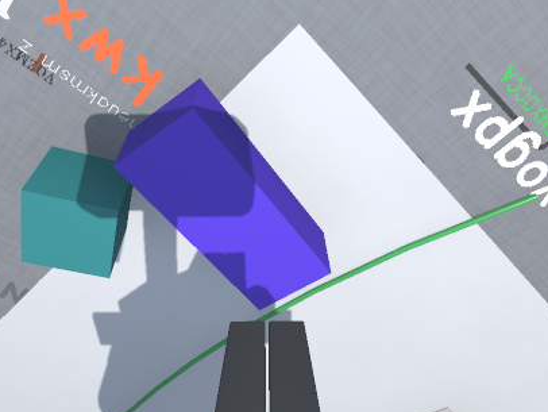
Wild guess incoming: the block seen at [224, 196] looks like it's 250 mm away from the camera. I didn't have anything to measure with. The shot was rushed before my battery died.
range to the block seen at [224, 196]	203 mm
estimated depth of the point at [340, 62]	208 mm
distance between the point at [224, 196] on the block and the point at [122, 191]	44 mm
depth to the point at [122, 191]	210 mm
